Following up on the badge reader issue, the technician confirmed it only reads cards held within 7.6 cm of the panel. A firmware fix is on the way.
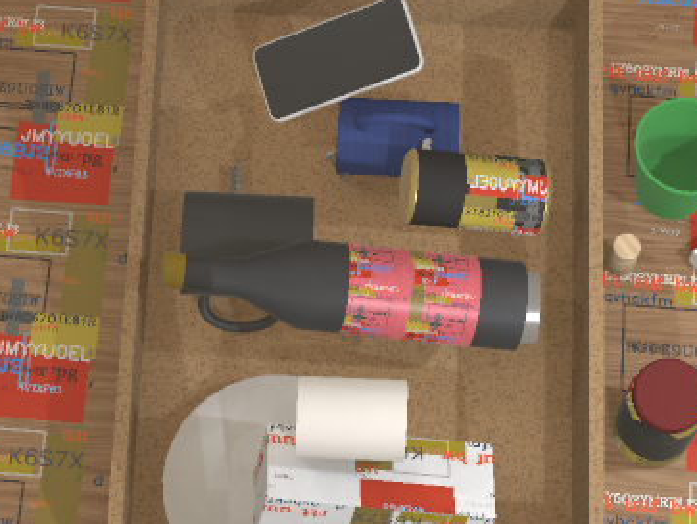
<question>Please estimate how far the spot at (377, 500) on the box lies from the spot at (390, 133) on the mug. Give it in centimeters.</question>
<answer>The distance is about 34 cm.</answer>
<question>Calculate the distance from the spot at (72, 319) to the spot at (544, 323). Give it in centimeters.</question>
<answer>They're about 42 cm apart.</answer>
